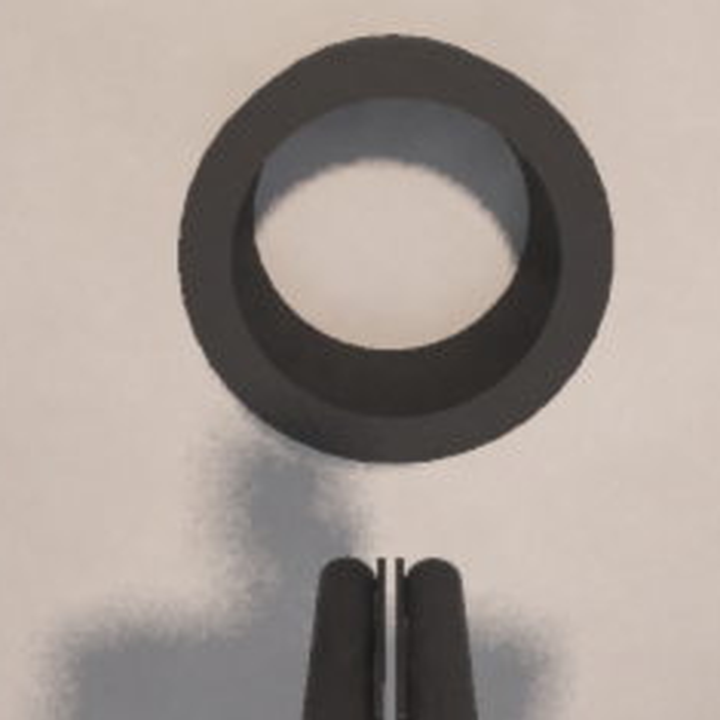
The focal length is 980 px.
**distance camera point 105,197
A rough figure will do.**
approximately 27 cm

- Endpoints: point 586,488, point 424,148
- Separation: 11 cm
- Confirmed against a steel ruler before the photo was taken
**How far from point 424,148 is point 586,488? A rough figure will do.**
11 cm

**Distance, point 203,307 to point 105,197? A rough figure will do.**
approximately 6 cm

